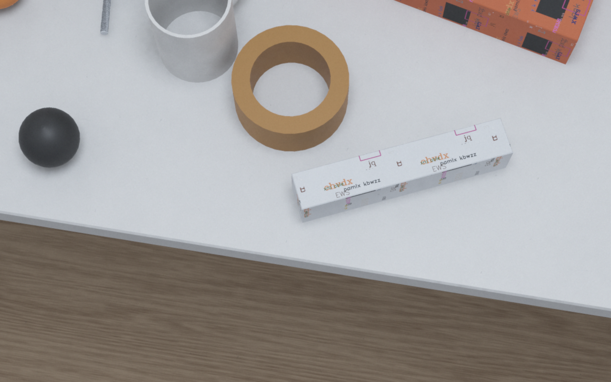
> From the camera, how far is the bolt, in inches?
44.4in.
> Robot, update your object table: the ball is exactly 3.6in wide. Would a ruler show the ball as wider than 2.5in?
Yep.
